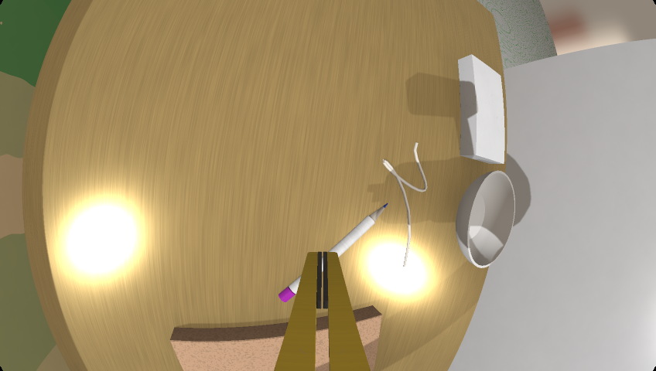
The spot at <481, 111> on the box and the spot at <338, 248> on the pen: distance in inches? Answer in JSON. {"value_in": 9.1}
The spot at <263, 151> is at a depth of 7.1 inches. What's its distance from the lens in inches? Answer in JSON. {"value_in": 7.1}
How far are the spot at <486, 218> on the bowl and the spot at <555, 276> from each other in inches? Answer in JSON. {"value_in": 12.5}
